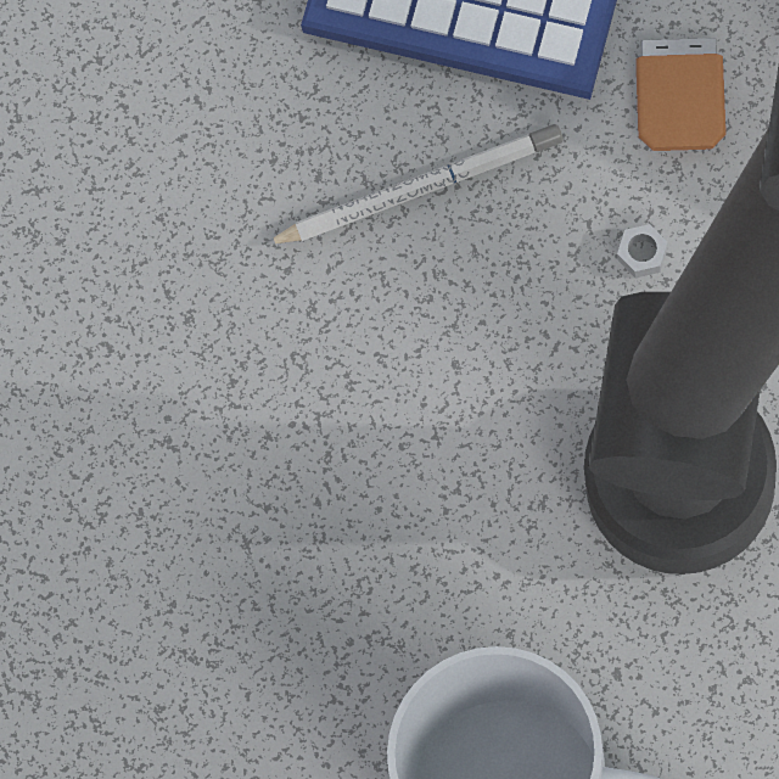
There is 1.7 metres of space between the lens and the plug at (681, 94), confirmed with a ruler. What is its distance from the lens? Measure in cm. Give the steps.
Distance = 170.0 cm (given)
There's nothing to calculate: the depth is 170.0 cm.
